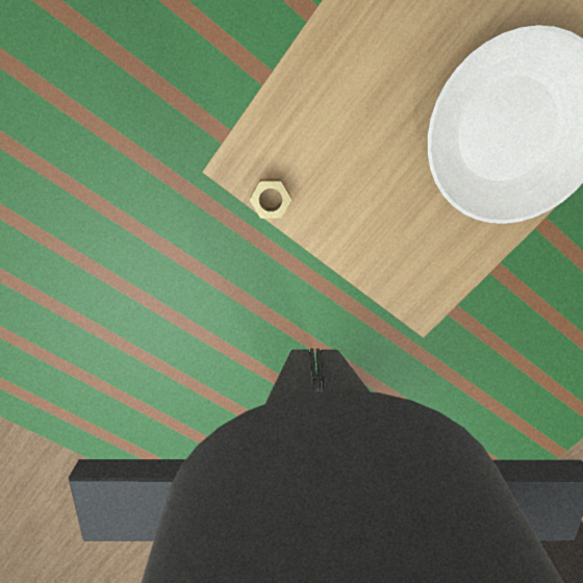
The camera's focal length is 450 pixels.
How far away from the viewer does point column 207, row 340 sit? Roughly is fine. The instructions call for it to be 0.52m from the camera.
0.47m
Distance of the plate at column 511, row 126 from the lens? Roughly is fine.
0.39m
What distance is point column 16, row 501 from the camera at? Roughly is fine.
1.65m
